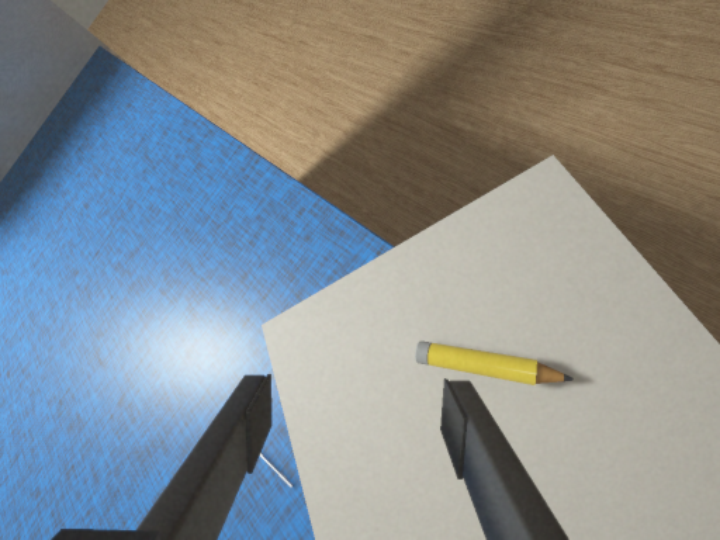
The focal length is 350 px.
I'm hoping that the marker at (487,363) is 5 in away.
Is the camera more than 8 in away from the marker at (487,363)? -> Yes.
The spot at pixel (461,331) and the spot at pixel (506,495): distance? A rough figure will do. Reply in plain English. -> Approximately 9 in.
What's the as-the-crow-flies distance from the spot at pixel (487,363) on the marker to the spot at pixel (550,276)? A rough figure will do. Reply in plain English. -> approx 3 in
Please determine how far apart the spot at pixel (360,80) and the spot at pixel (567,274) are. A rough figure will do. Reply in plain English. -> My estimate is 58 in.
